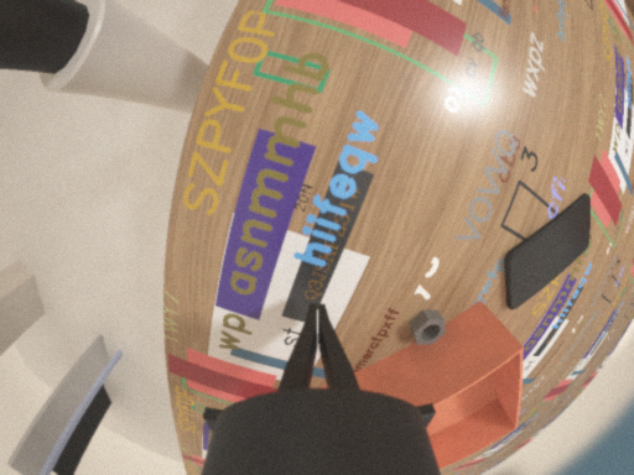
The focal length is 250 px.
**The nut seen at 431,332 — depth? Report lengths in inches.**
7.1 inches

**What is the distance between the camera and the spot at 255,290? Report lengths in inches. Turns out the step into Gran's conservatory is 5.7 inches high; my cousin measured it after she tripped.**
6.6 inches

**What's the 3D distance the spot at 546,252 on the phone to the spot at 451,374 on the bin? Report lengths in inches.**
5.5 inches

